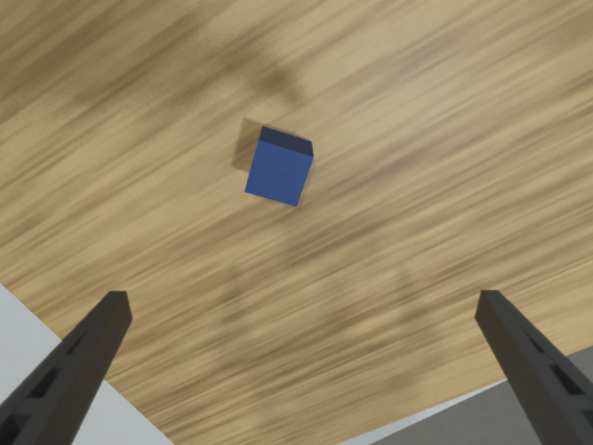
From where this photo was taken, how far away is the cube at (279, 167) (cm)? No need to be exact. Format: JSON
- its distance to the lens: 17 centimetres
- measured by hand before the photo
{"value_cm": 17}
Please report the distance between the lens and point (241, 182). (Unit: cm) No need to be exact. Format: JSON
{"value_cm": 20}
